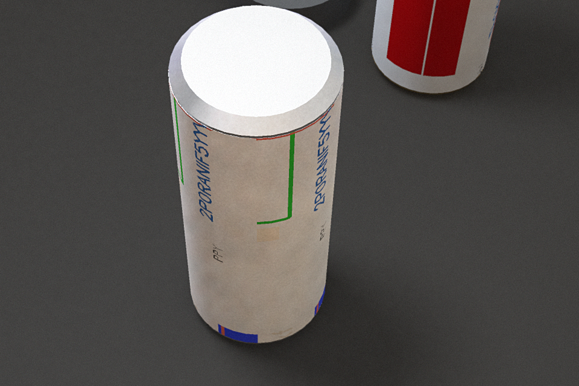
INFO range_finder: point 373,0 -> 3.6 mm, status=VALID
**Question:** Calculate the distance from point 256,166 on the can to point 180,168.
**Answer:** 38 mm.

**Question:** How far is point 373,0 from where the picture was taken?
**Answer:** About 534 mm, going by the photo. Is 3.6 mm a typo?

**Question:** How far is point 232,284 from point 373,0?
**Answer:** 204 mm.

